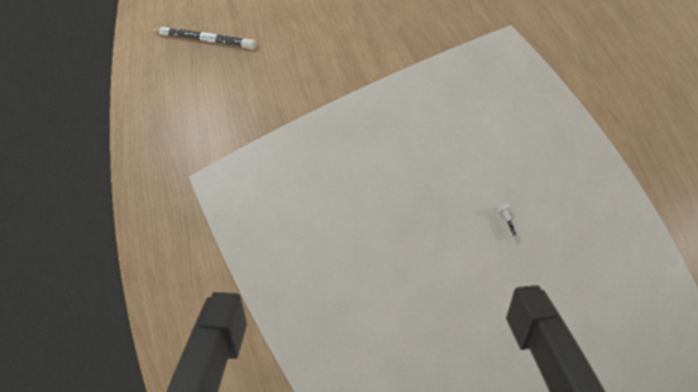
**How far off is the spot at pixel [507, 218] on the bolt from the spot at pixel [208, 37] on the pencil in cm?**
36.2 cm

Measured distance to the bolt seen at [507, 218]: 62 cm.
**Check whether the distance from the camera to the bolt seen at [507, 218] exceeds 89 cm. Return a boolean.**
False

